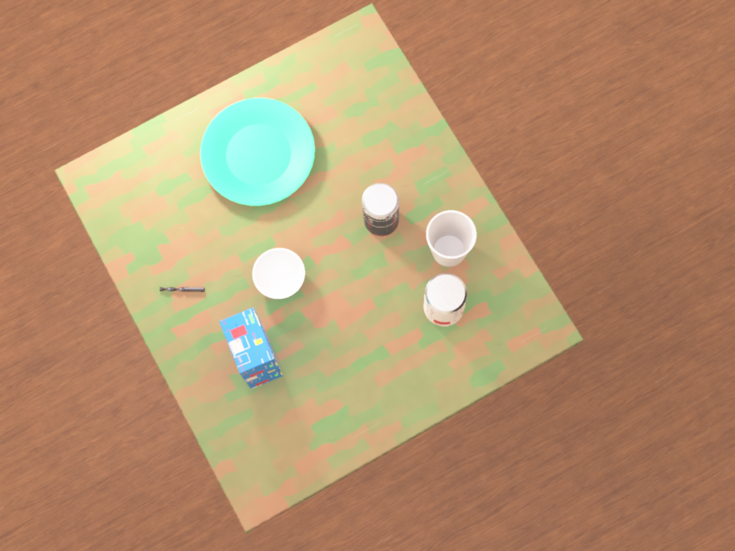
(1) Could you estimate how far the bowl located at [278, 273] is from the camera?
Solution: 2.27 metres
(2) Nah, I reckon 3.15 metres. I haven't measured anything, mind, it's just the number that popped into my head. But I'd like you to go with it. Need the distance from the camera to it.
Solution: 2.27 metres
